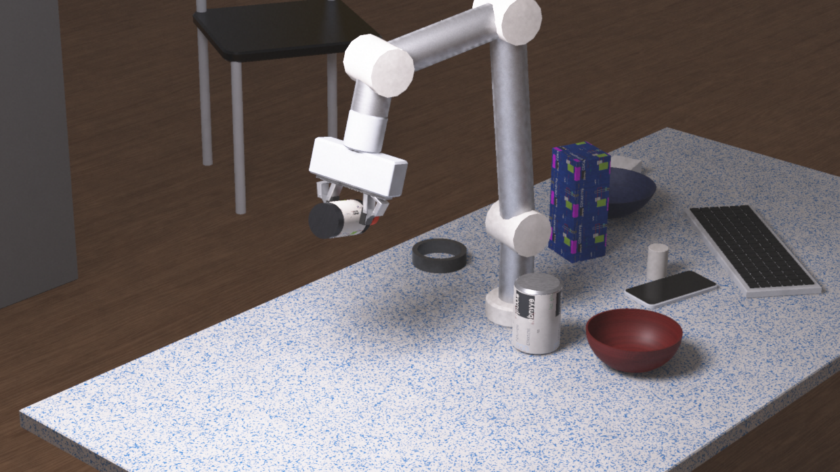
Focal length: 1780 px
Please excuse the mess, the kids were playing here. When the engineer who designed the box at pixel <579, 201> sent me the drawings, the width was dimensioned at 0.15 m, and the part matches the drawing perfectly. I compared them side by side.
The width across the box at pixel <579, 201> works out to 0.15 m.
